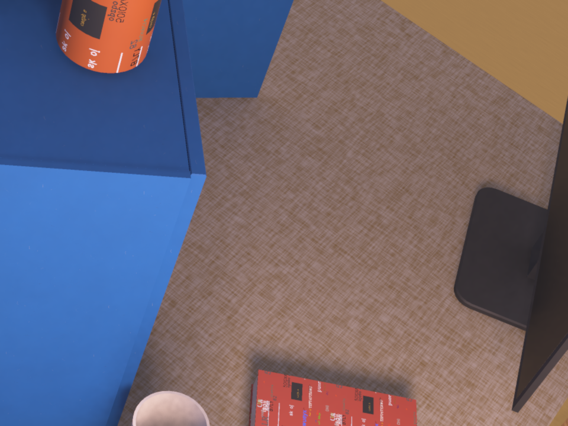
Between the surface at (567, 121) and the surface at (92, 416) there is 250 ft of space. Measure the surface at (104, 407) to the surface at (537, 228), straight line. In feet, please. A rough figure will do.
2 ft

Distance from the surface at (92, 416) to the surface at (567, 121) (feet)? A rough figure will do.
That 250 ft doesn't fit this picture. I'd estimate 3 ft.

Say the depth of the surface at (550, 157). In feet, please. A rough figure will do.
6 ft

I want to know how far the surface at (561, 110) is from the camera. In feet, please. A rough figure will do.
10 ft

